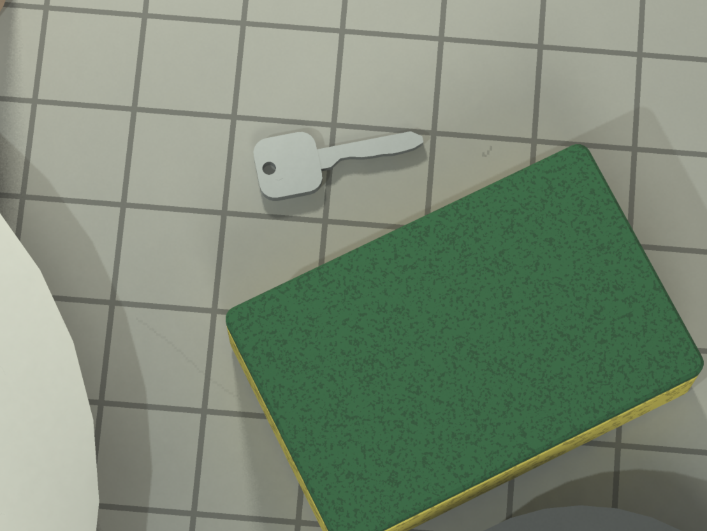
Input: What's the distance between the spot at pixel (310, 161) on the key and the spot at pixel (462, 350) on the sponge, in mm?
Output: Roughly 80 mm.
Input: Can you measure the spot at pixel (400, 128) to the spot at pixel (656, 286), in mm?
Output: Straight line: 95 mm.
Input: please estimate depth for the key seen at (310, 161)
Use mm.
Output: Roughly 706 mm from the viewpoint.
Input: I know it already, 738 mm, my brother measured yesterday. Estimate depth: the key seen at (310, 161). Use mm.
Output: That's 738 mm.
